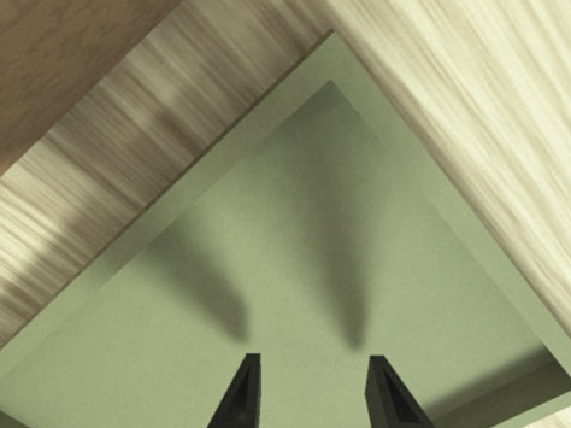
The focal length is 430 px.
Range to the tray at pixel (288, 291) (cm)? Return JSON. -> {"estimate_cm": 12.5}
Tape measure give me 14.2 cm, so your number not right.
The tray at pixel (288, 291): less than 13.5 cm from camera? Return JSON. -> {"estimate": false}
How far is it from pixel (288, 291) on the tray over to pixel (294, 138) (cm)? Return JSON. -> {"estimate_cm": 5.2}
